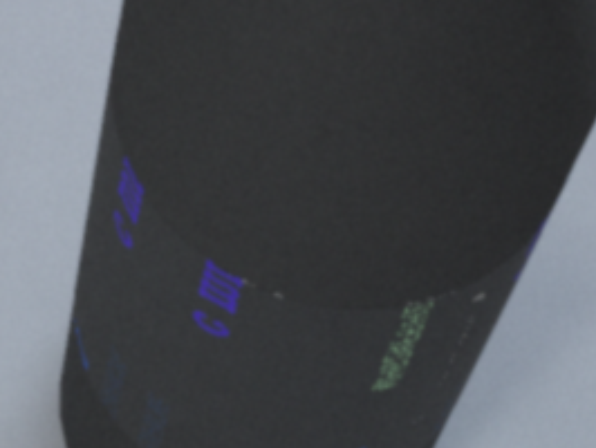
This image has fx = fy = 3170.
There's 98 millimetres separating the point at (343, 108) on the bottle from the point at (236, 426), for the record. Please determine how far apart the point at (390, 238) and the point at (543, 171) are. approximately 22 millimetres
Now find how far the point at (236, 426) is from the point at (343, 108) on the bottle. 98 millimetres
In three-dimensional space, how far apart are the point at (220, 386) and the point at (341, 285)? approximately 48 millimetres
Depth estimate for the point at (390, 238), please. approximately 407 millimetres
